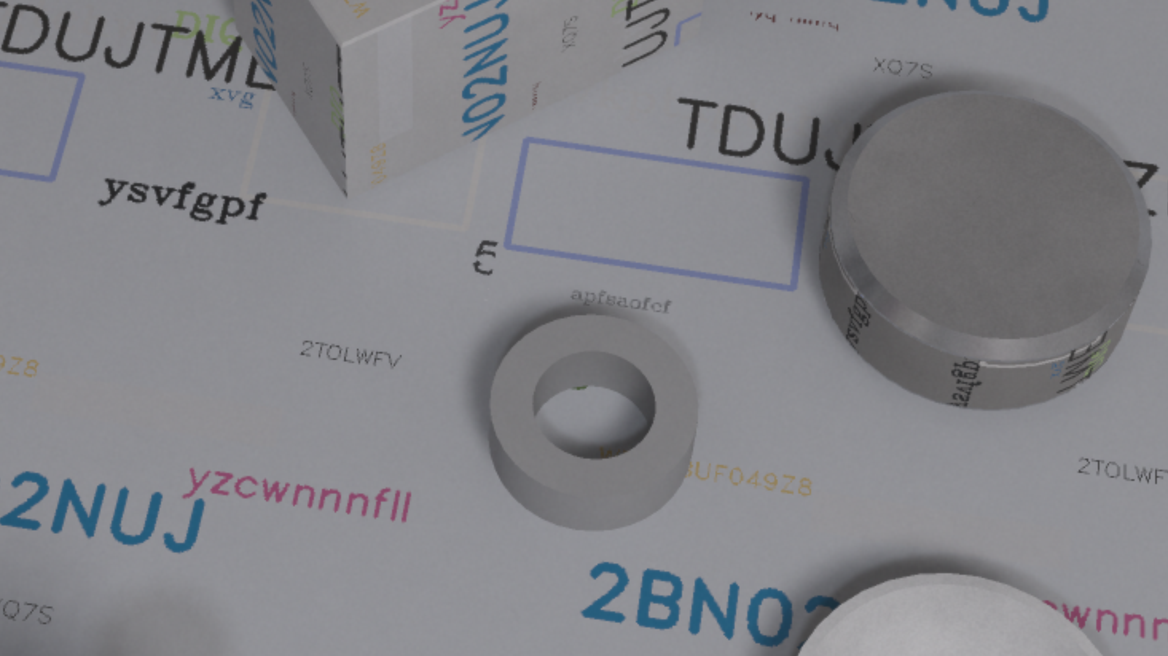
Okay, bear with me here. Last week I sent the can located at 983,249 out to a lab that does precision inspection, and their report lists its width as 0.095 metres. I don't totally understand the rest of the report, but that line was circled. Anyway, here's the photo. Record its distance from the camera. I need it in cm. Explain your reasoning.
True size ≈ 9.5 cm, as given
Edge pixels: (832, 189), (1132, 309)
Size in the image = √((1132 − 832)² + (309 − 189)²) = 323 px
Focal length ≈ 2890 px
Distance = focal length × true size / size in the image = 2890 × 9.5 / 323 = 85.0 cm
